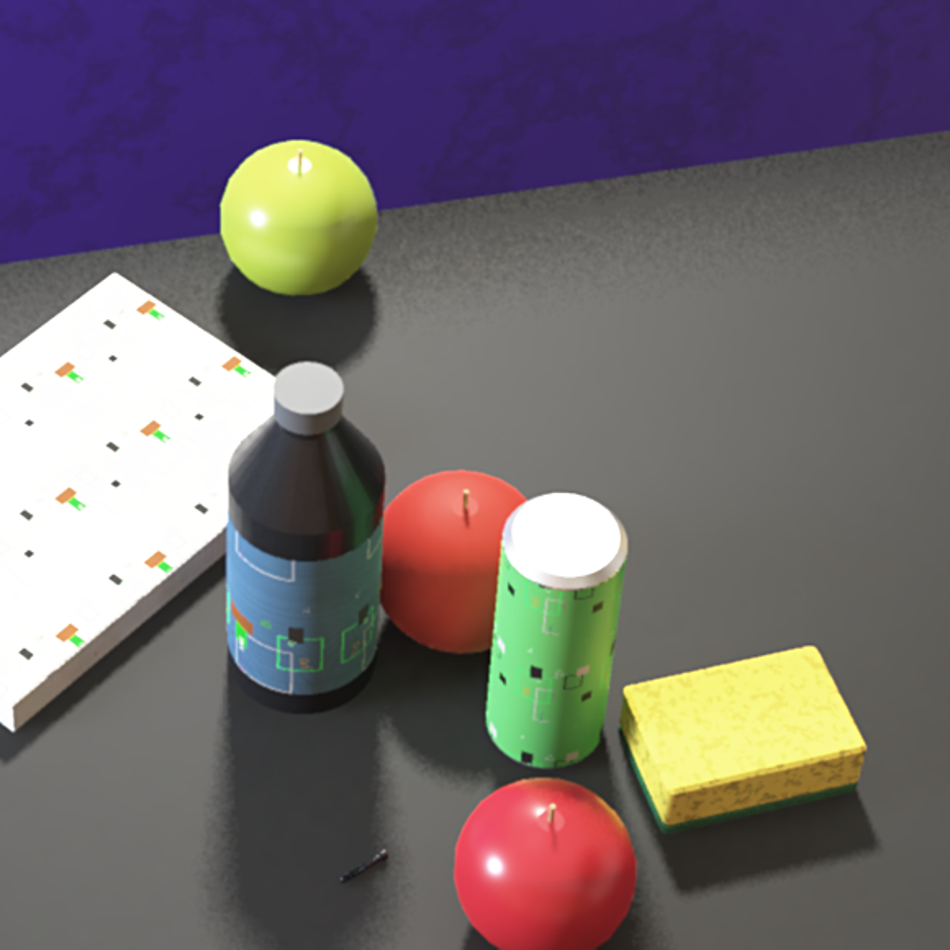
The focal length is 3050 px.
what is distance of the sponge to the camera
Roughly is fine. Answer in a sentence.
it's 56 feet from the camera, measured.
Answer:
I think there's been a mix-up: it looks like 4 feet, not 56 feet.
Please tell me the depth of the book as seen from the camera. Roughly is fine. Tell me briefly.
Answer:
5 feet.
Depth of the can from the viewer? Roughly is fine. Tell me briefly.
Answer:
4 feet, roughly.
